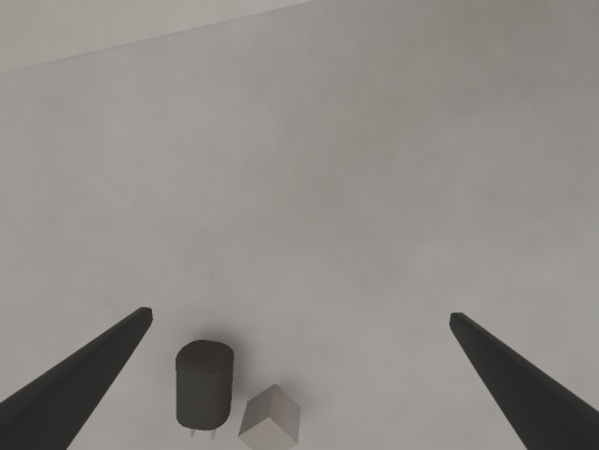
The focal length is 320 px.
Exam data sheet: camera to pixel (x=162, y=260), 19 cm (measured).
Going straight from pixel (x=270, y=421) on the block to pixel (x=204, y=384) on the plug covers 4 cm.
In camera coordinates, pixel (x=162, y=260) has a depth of 19 cm.
